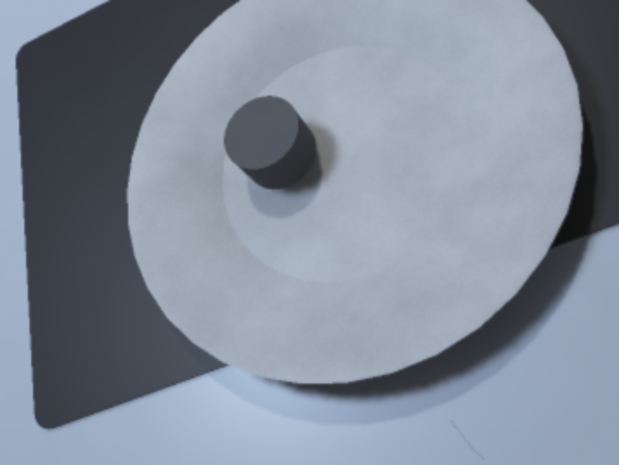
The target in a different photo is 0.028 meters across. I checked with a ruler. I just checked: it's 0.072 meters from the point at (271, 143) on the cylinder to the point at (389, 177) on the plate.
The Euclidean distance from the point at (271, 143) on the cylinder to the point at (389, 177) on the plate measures 0.072 meters.
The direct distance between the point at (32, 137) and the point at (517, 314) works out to 0.384 meters.
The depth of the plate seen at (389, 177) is 0.386 meters.
